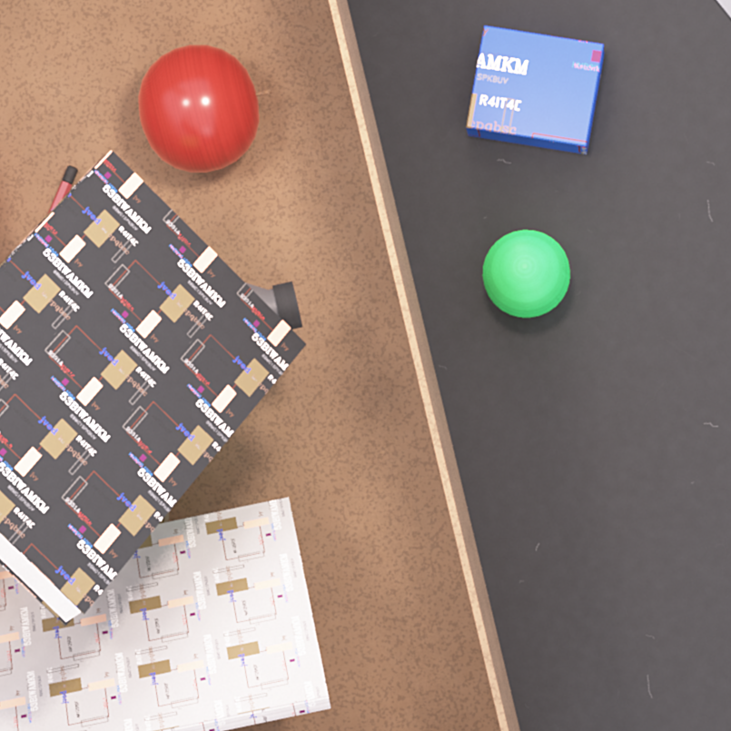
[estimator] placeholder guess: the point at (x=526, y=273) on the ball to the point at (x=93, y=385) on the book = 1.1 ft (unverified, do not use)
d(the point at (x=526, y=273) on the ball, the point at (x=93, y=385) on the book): 1 ft
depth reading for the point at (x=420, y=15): 7 ft
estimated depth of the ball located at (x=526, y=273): 6.7 ft
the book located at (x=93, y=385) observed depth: 6.1 ft
